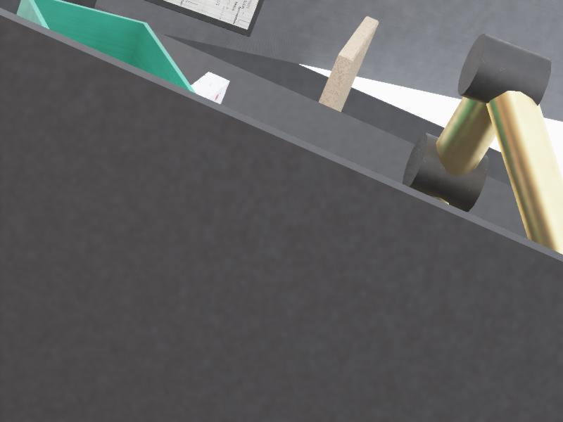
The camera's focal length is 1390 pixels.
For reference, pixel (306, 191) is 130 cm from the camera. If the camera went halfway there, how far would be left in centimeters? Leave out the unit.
65
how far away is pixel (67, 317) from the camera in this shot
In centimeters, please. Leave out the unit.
139
